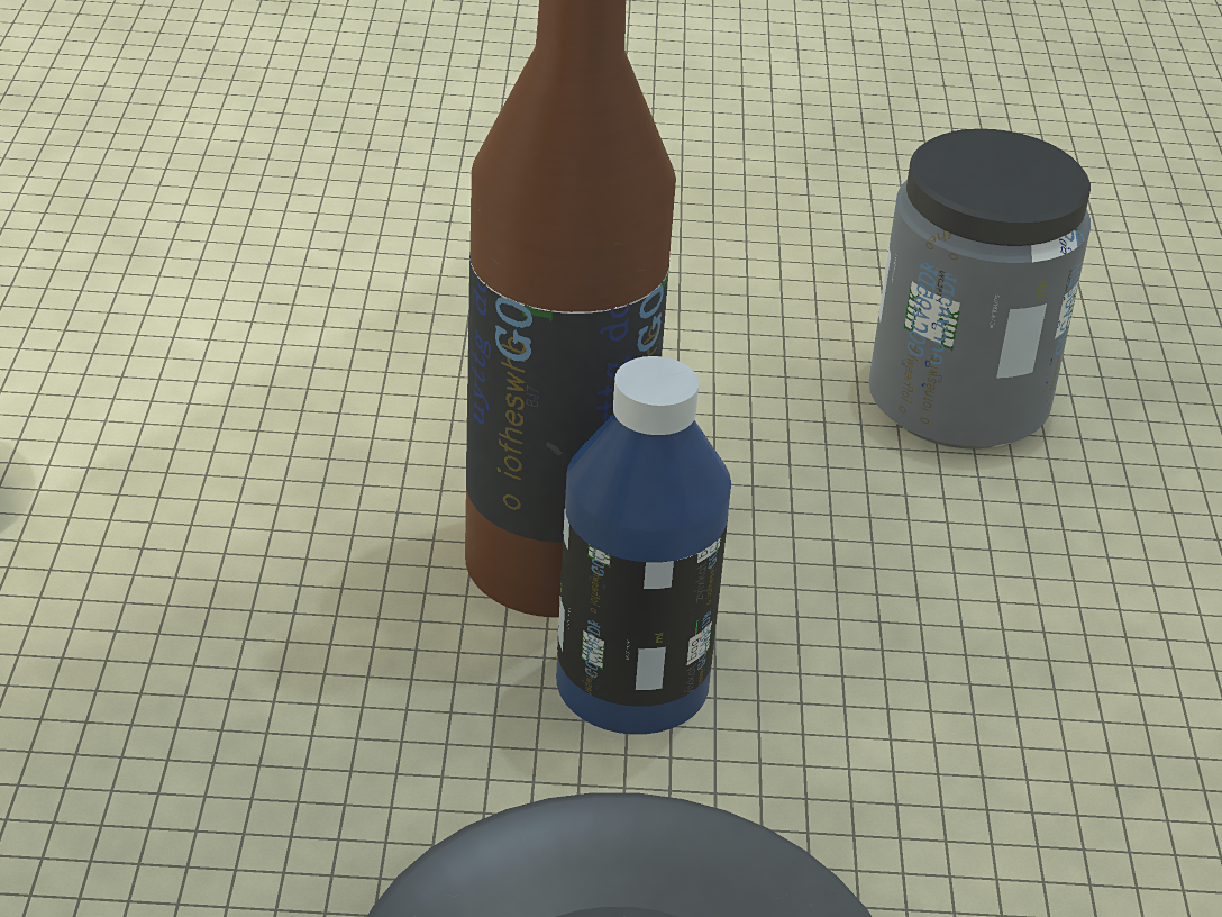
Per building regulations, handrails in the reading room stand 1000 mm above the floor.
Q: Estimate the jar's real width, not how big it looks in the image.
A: 83 mm
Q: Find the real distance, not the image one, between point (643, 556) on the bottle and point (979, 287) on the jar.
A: 238 mm
